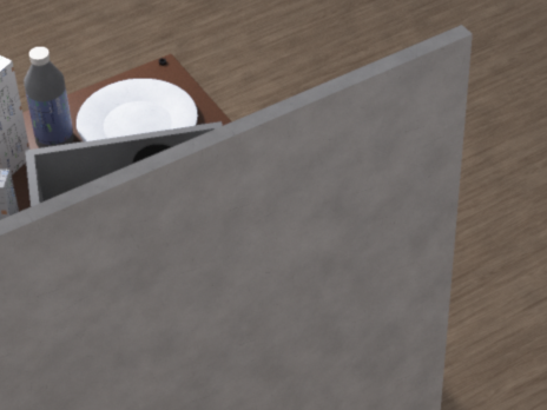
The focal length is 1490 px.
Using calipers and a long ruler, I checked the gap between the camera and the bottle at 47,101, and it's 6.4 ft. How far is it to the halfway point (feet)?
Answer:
3.2 ft
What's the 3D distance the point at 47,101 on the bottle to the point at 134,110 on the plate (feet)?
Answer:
Approximately 0.5 ft
